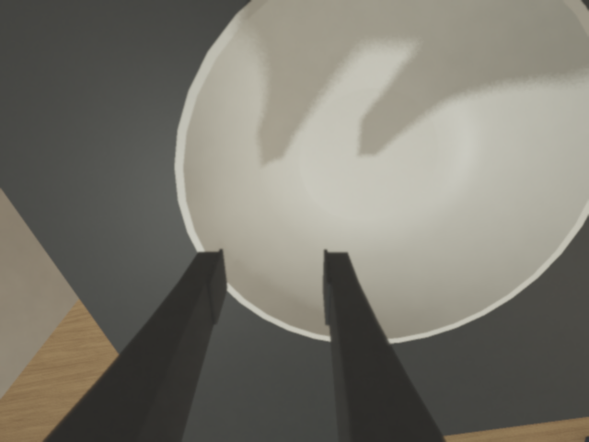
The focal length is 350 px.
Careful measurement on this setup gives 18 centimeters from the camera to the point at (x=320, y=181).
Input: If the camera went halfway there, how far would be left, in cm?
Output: 9 cm
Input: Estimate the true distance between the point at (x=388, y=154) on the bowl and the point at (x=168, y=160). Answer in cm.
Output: 11 cm
